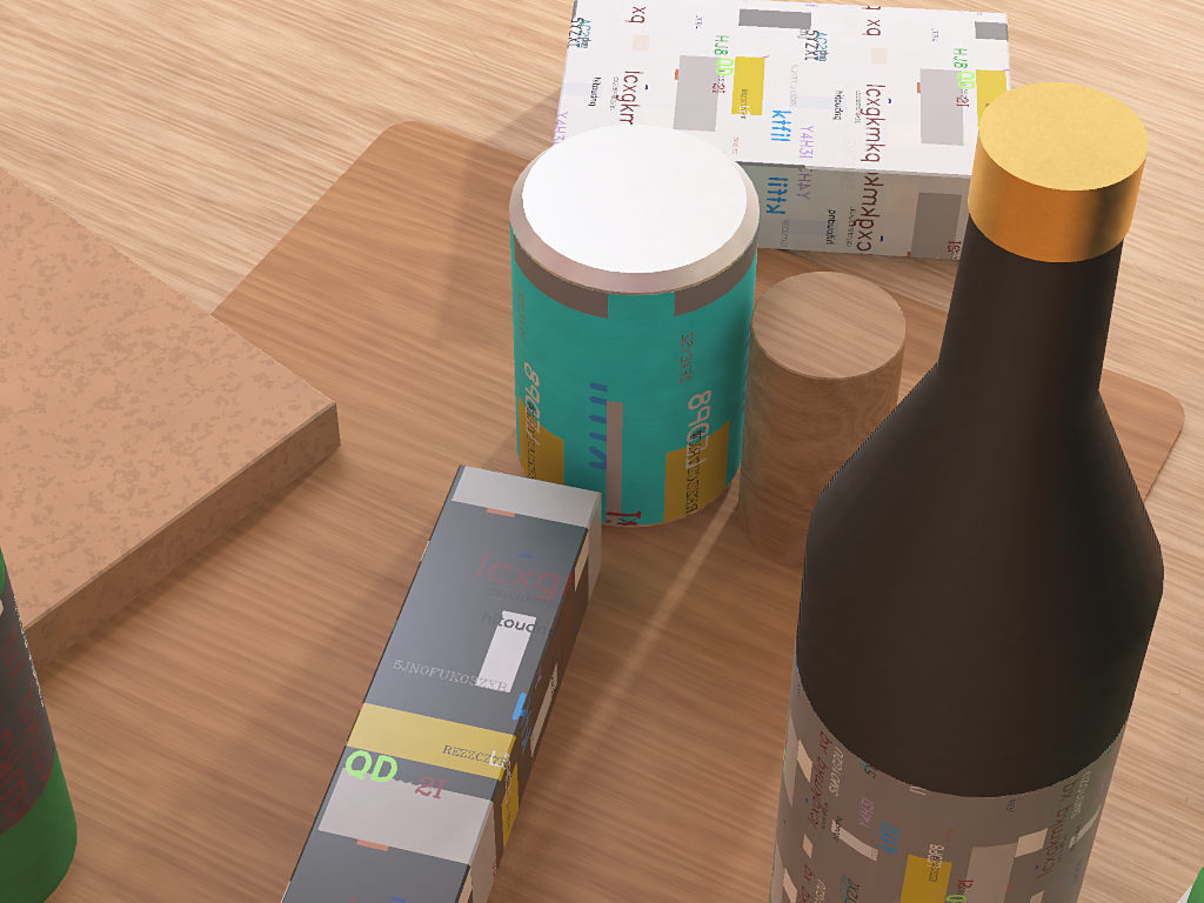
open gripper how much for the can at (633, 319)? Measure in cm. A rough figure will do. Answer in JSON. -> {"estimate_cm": 7}
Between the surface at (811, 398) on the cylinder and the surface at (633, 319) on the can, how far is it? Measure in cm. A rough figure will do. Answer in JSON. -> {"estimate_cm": 6}
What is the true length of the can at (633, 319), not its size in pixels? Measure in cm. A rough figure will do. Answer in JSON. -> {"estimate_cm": 13}
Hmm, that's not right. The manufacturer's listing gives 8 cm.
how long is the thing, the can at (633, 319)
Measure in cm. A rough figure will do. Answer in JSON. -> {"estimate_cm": 8}
